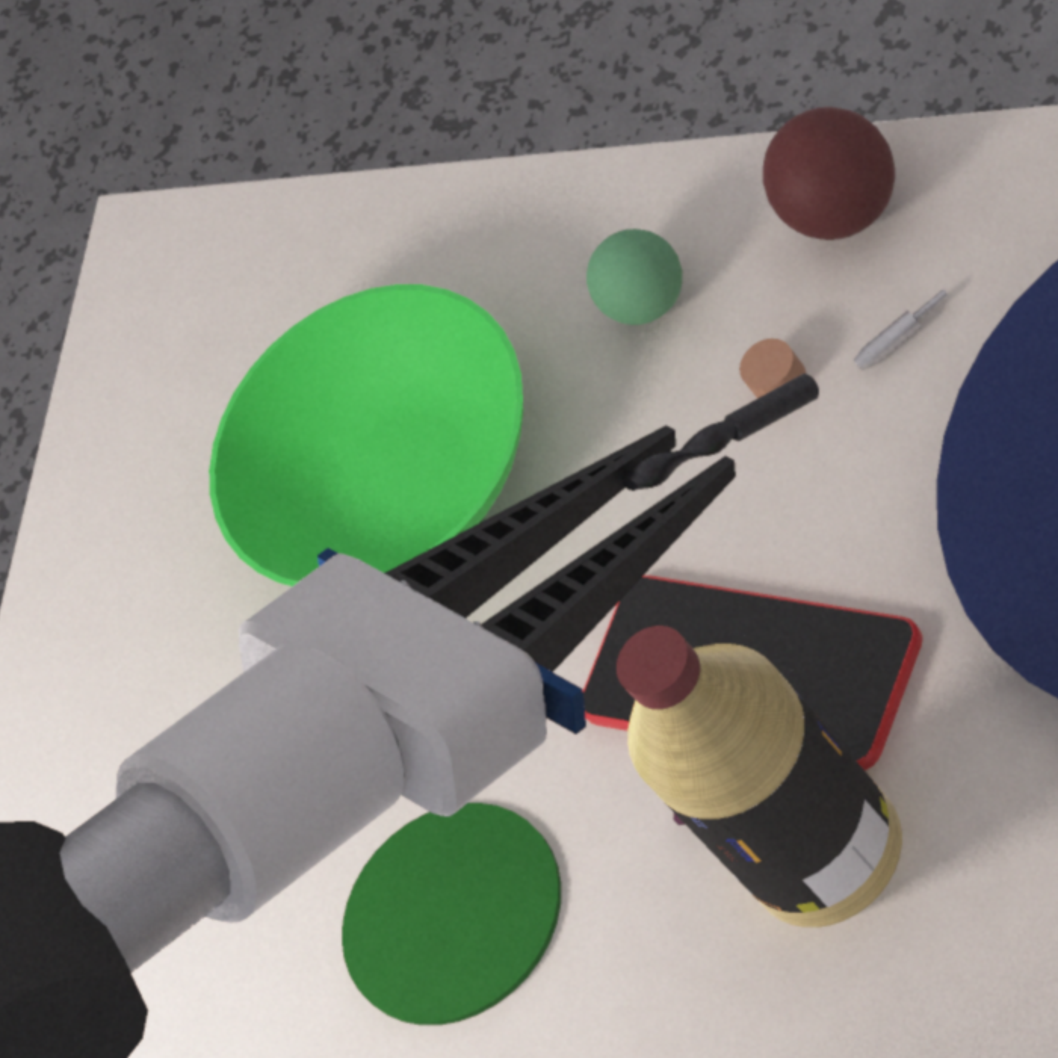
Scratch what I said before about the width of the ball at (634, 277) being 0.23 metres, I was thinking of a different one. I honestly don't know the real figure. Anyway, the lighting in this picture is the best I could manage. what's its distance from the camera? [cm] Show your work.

Actual span ~ 4.1 cm
Endpoints: (600, 310), (667, 244)
Apparent span = sqrt((667 - 600)**2 + (310 - 244)**2) = 94 px
Focal length ~ 5240 px
Depth = focal length * actual span / apparent span = 5240 * 4.1 / 94 = 228.6 cm
